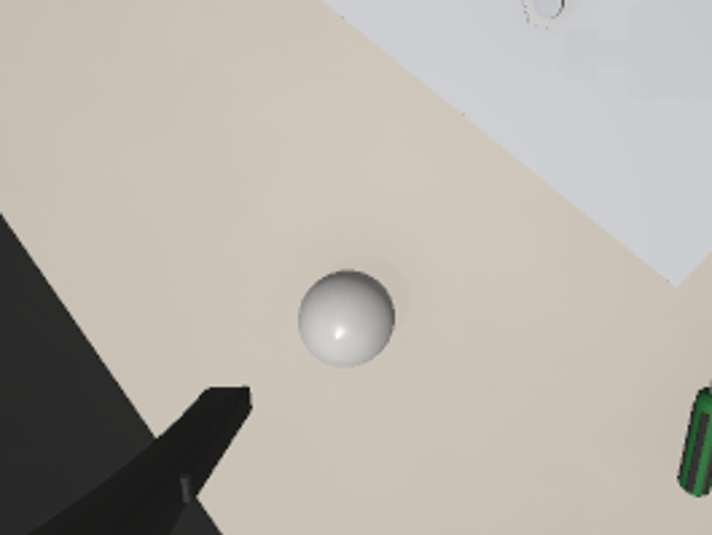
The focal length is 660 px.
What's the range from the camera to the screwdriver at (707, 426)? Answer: 394 millimeters
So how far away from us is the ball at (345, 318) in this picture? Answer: 381 millimeters
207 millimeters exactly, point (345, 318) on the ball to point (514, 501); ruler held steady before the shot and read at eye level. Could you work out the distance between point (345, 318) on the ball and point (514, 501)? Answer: 207 millimeters
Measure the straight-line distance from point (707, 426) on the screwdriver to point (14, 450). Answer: 1587 millimeters
